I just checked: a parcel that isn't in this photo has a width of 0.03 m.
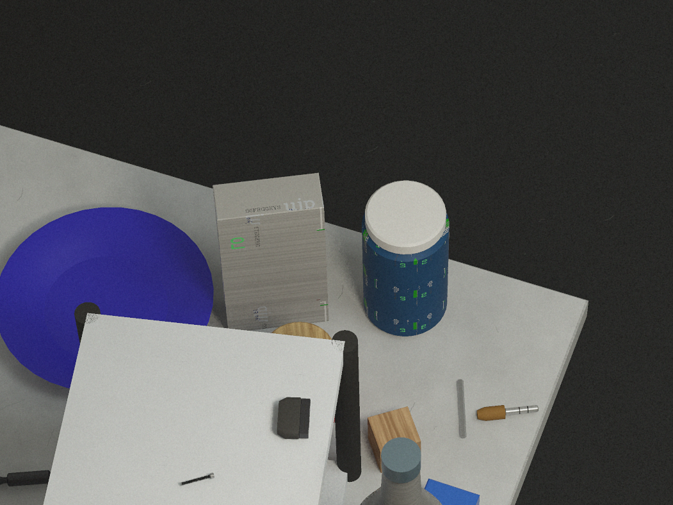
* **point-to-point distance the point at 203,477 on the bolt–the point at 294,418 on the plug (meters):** 0.09
